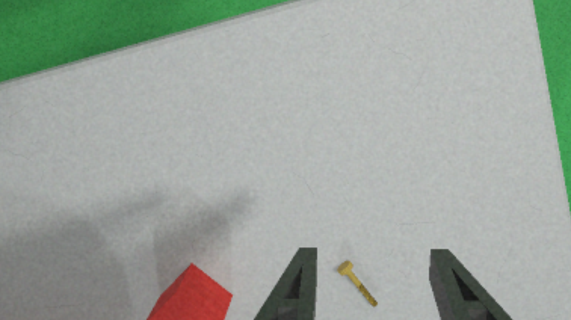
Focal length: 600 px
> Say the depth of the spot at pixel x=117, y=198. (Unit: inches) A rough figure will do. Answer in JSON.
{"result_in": 11}
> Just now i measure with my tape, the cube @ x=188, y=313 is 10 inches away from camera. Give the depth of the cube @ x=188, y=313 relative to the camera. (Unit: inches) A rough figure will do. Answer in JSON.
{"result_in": 10}
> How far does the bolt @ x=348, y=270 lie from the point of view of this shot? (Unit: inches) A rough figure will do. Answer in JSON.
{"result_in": 10}
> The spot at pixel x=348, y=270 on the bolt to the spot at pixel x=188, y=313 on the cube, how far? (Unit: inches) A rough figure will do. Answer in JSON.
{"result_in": 3}
